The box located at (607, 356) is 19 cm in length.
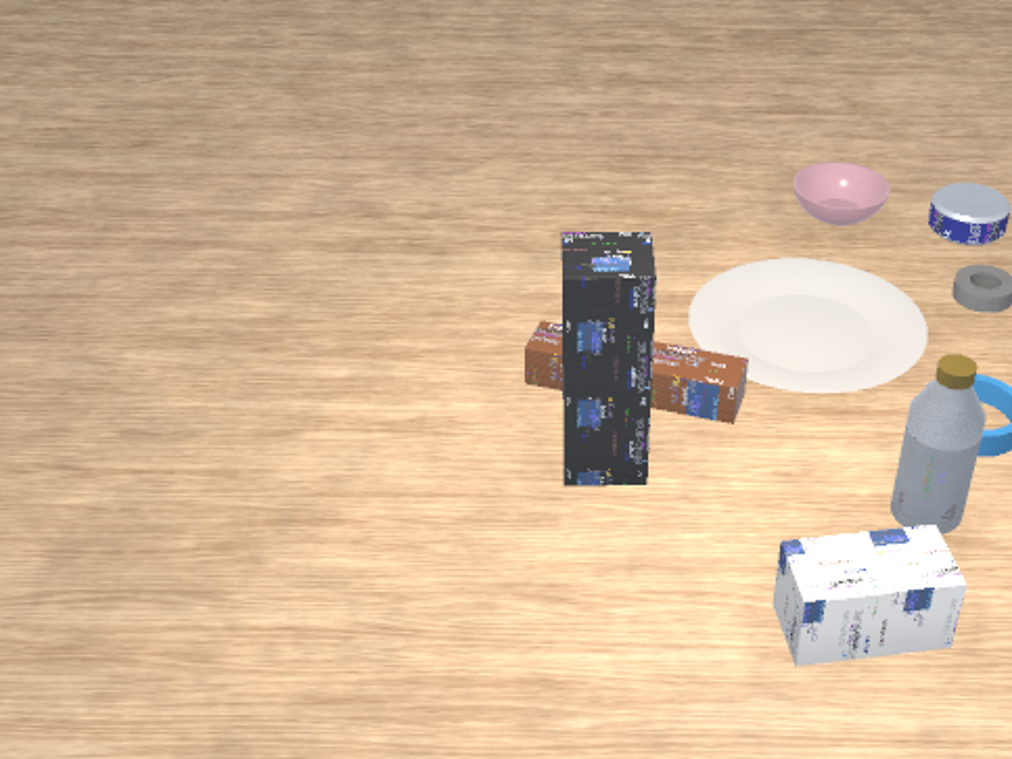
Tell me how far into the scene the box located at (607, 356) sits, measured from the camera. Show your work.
True size: about 19.0 cm (from the question)
Edge pixels: (609, 233), (609, 484)
Apparent size = 484 - 233 = 251 px
Focal length: about 1390 px
Depth = focal length * true size / apparent size = 1390 * 19.0 / 251 = 105.2 cm
